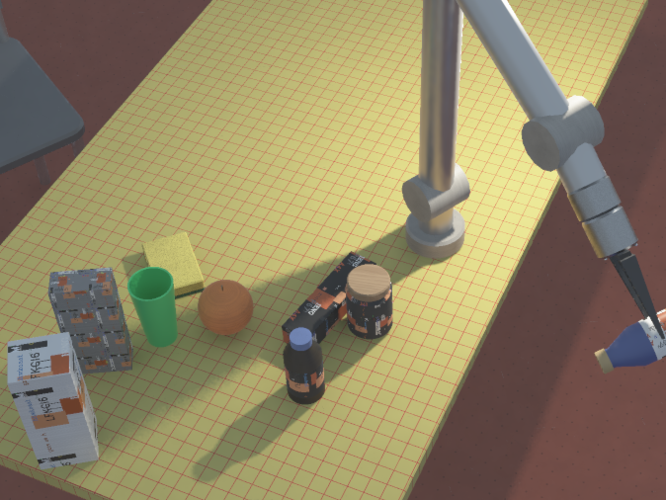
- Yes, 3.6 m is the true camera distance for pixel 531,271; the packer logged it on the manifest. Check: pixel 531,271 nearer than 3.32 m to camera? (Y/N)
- N
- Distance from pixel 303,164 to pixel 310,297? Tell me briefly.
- Straight line: 0.4 m.
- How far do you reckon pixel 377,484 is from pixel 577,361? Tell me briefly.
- Straight line: 1.5 m.
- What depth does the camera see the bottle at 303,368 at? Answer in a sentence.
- It's 2.03 m away.
